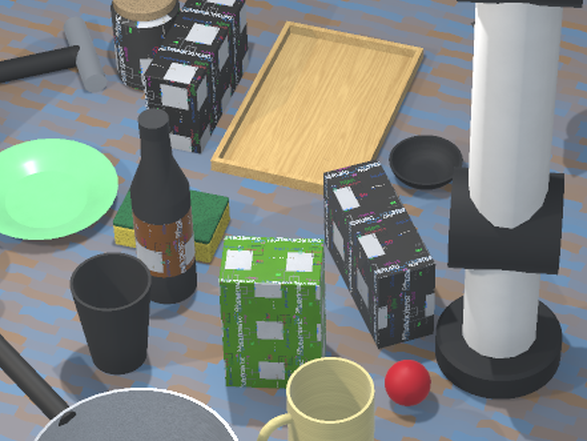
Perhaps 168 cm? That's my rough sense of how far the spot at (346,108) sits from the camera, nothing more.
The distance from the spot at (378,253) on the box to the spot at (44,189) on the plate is 43 cm.
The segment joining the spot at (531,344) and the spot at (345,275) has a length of 22 cm.
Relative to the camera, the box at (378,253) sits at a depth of 213 cm.
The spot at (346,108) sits 244 cm from the camera.
